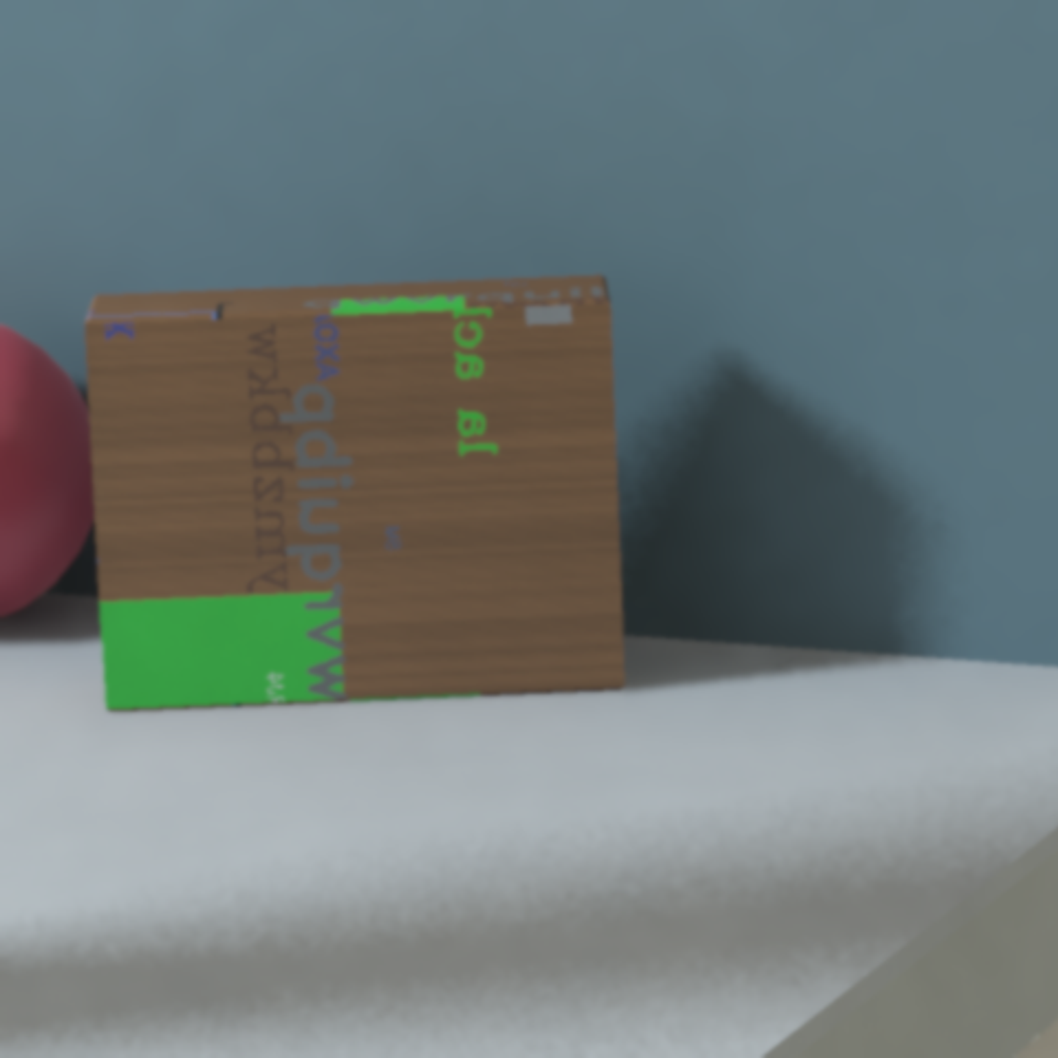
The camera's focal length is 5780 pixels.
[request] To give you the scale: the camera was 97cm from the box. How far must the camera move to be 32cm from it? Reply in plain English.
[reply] Going by the figure you gave, it's 65cm.
